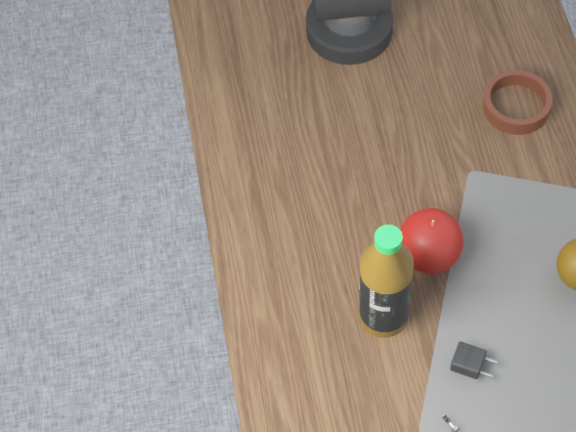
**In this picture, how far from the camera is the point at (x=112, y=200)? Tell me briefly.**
Around 7.8 feet.

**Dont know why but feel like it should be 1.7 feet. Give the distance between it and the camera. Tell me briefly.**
Approximately 7.8 feet.

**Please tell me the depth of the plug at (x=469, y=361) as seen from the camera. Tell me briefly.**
Roughly 4.5 feet.

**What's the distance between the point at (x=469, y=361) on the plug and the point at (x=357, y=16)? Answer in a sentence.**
It's about 1.6 feet.

